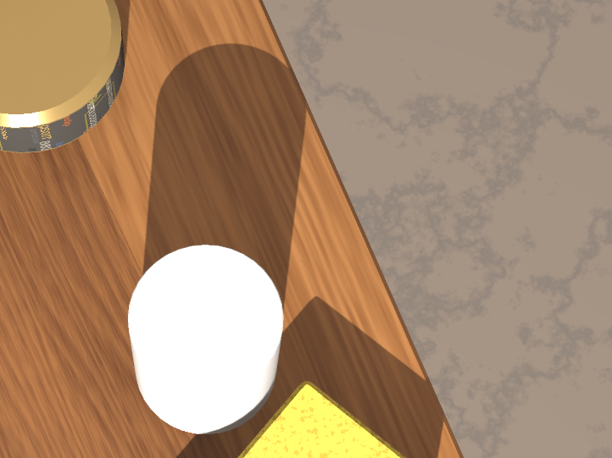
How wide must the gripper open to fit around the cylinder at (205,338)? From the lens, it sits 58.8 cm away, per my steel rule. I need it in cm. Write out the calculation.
Depth ≈ 58.8 cm (from the question)
Edge pixels: (130, 339), (280, 339)
Span in the image = 280 − 130 = 150 px
Focal length ≈ 1650 px
Actual span = depth × span in the image / focal length = 58.8 × 150 / 1650 = 5.3 cm
